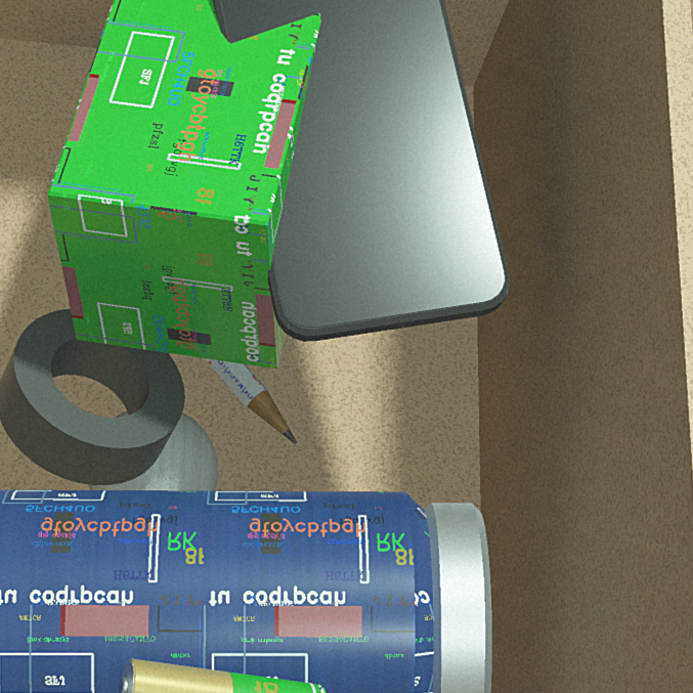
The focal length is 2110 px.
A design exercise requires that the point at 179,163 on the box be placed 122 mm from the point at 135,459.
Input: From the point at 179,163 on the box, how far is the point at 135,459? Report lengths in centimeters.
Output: 9.7 centimeters
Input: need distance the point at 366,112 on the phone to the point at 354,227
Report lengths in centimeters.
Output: 3.8 centimeters
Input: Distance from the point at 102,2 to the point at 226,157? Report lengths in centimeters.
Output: 17.2 centimeters
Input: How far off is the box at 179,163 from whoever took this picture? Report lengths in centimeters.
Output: 60.3 centimeters
